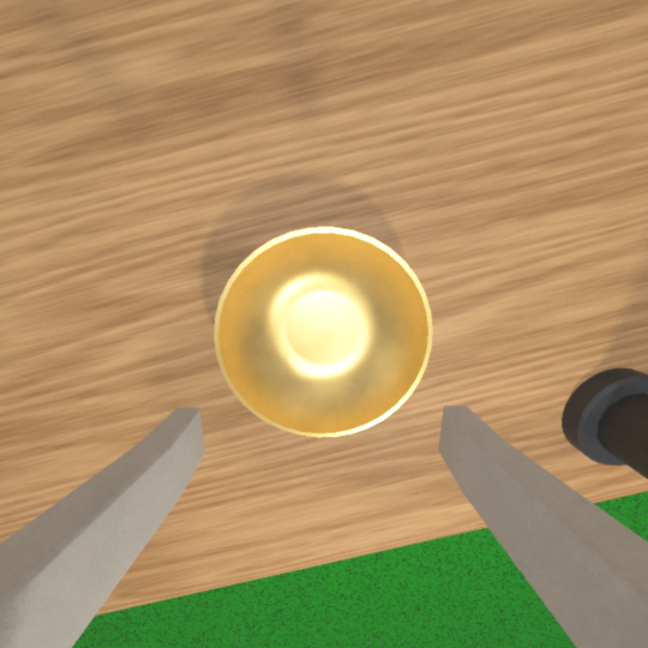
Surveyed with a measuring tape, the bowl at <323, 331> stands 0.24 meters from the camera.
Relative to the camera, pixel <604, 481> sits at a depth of 0.29 meters.
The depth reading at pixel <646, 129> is 0.21 meters.
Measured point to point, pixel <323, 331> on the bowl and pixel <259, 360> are 0.06 meters apart.
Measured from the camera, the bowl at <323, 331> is 0.24 meters away.
